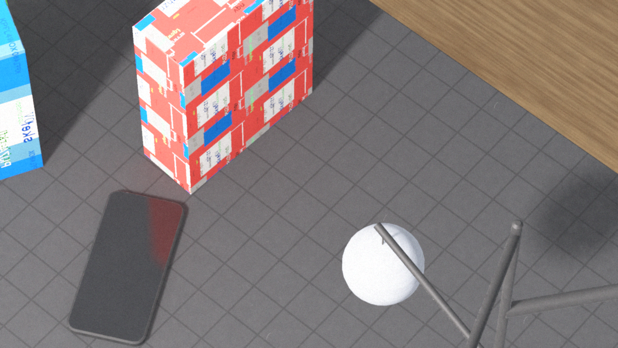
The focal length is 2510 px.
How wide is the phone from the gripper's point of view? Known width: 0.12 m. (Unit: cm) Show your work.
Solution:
Actual size: about 12.0 cm (from the question)
So the width is 12.0 cm.
